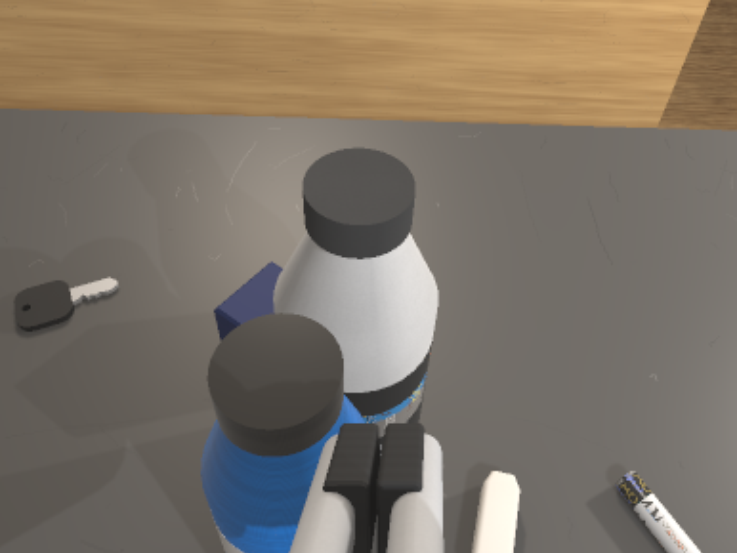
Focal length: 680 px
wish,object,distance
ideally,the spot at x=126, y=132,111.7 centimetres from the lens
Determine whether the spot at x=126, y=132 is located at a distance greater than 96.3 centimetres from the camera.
no
